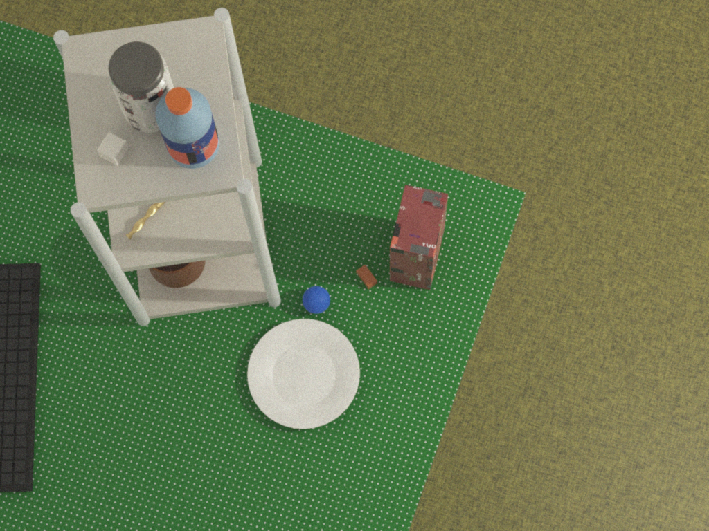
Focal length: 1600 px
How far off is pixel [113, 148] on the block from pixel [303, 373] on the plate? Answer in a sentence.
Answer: In the real scene, pixel [303, 373] on the plate and pixel [113, 148] on the block are separated by 0.62 metres, point to point.
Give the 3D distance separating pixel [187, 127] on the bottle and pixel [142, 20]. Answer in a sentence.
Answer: In the real scene, pixel [187, 127] on the bottle and pixel [142, 20] are separated by 1.72 metres, point to point.
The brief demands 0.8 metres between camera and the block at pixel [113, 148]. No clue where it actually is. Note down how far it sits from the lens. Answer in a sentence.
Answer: The block at pixel [113, 148] sits 1.97 metres from the camera.
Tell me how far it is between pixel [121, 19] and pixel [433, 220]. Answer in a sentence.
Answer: The segment joining pixel [121, 19] and pixel [433, 220] has a length of 1.43 metres.
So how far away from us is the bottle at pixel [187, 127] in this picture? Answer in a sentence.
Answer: In camera coordinates, the bottle at pixel [187, 127] has a depth of 1.87 metres.
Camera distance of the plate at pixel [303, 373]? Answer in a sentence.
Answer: Relative to the camera, the plate at pixel [303, 373] sits at a depth of 2.46 metres.
